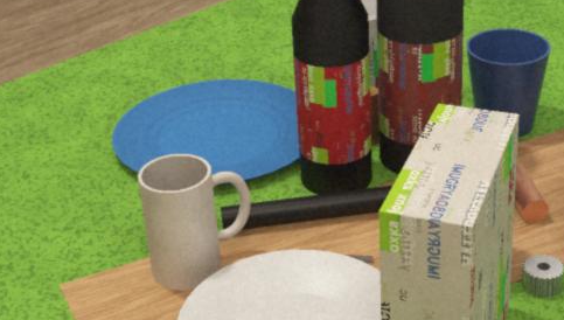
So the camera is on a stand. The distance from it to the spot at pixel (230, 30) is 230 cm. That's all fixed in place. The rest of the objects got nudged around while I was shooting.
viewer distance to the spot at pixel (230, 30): 230 cm
